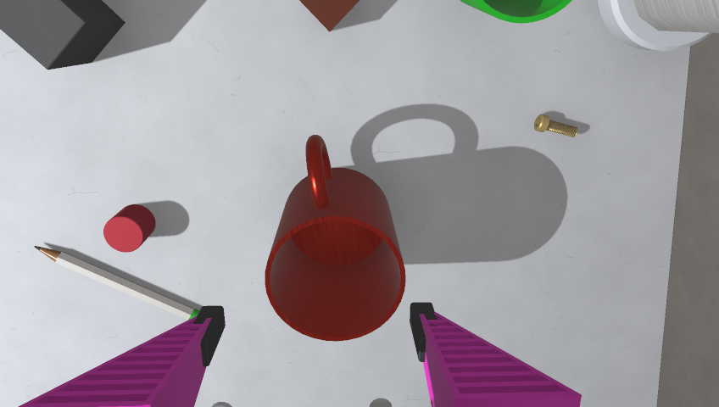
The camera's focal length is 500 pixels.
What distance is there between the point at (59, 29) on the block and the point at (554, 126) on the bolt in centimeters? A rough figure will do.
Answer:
32 centimeters
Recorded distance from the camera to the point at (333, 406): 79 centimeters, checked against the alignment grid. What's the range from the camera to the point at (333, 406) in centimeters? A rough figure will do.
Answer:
79 centimeters
